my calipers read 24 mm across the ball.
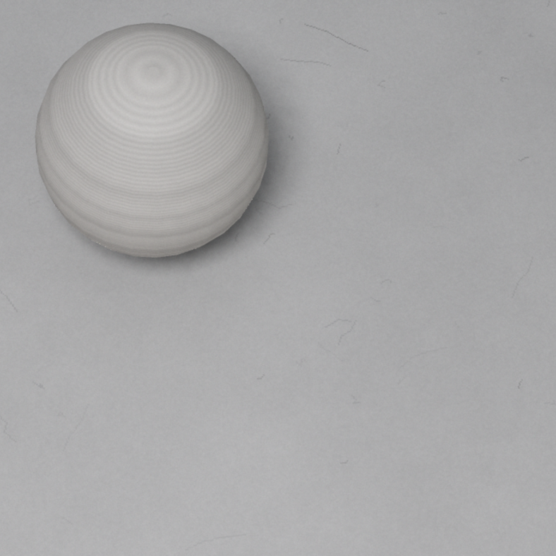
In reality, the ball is 24 mm wide.
